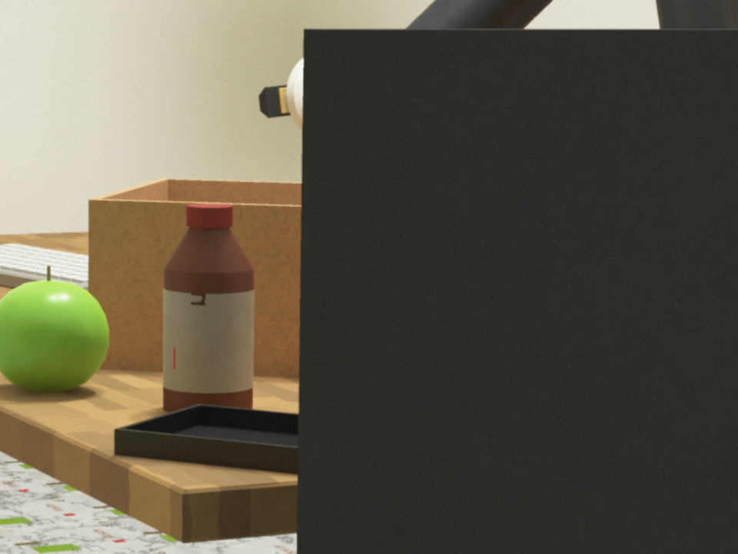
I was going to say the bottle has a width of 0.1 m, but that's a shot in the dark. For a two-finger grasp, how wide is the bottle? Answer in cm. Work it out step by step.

Distance ≈ 168.8 cm
Edges: (164, 308), (253, 308)
Apparent size = 253 − 164 = 89 px
Focal length ≈ 2650 px
True size = distance × apparent size ÷ focal length = 168.8 × 89 ÷ 2650 = 5.7 cm
